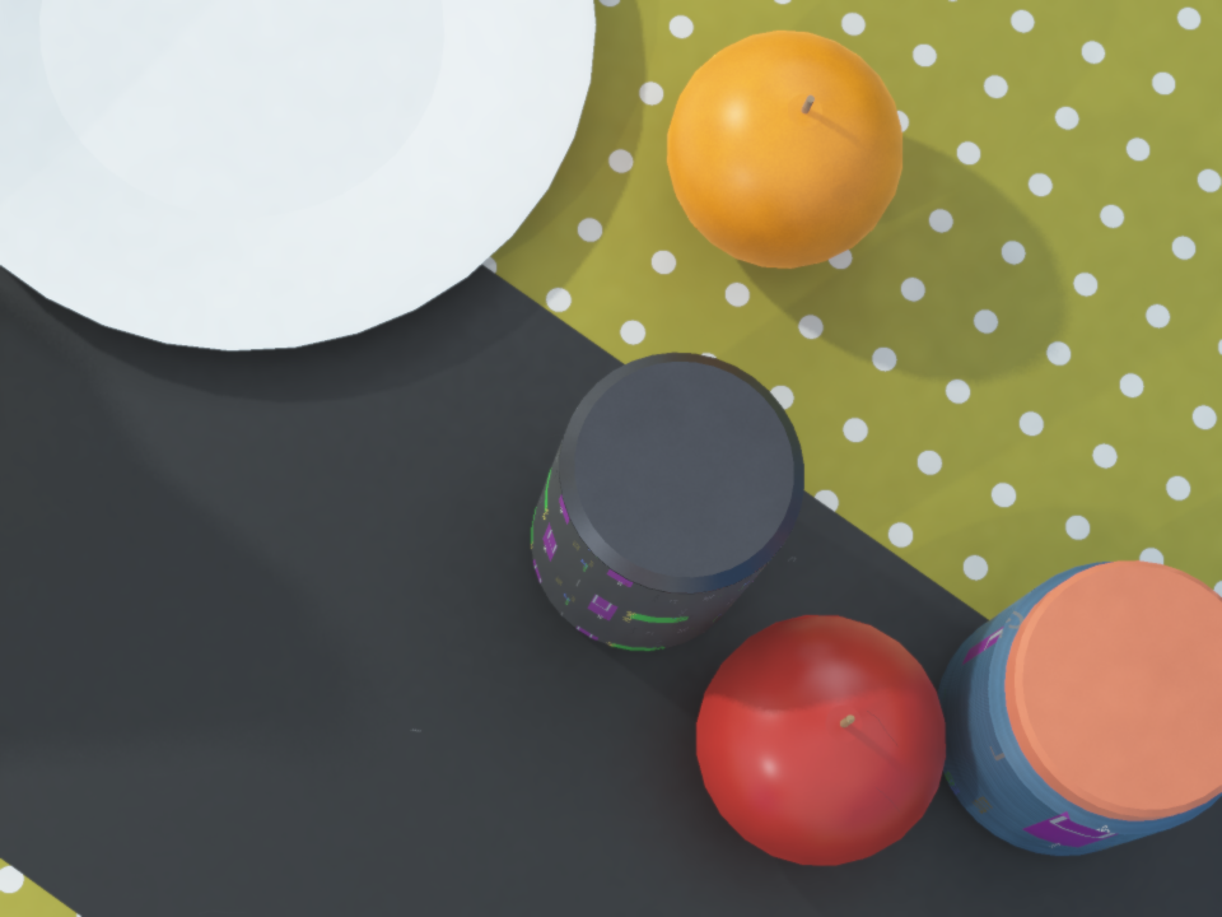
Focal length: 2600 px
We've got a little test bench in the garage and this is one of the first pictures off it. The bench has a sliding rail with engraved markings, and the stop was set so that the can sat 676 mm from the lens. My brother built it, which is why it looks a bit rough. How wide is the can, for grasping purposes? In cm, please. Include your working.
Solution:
Depth ≈ 67.6 cm (your figure)
Edges: (555, 459), (779, 548)
Apparent size = √((779 − 555)² + (548 − 459)²) = 241 px
Actual size = depth × apparent size ÷ focal length = 67.6 × 241 ÷ 2600 = 6.3 cm
